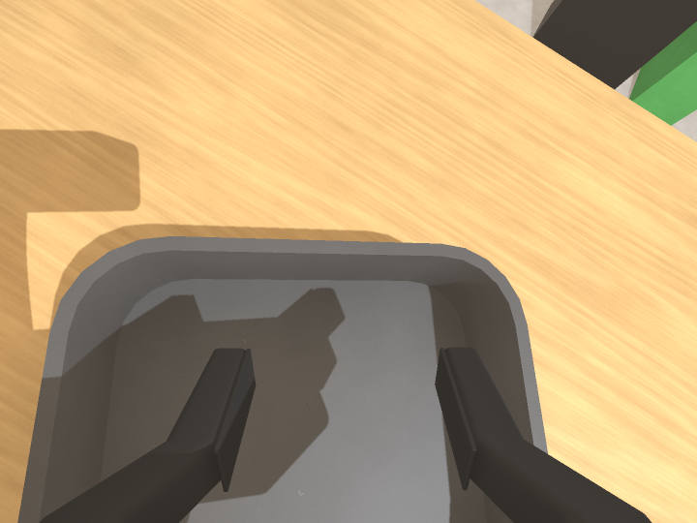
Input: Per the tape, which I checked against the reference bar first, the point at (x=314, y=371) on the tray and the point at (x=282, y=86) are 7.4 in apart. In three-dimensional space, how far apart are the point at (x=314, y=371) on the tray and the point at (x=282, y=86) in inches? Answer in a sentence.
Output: It comes to 7.4 in.
